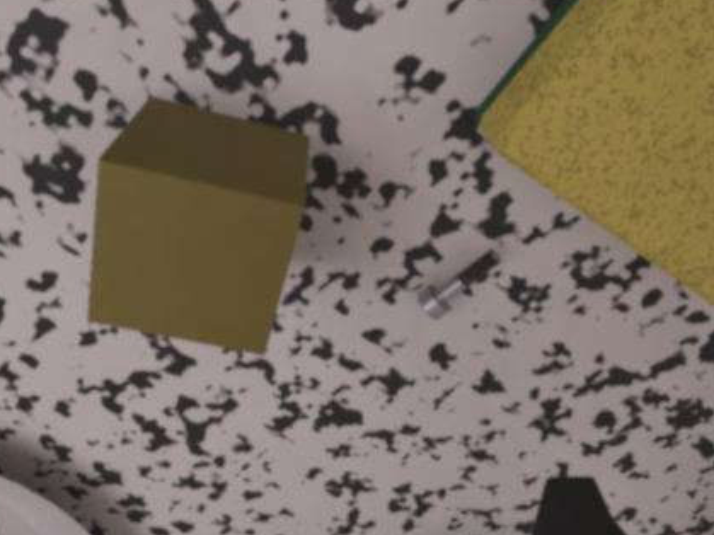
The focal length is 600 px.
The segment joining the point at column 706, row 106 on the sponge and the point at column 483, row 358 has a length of 12 cm.
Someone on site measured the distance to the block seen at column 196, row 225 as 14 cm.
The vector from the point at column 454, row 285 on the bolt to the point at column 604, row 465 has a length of 13 cm.
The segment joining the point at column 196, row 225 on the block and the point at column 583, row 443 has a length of 20 cm.
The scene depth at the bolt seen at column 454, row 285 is 20 cm.
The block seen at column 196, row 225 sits 14 cm from the camera.
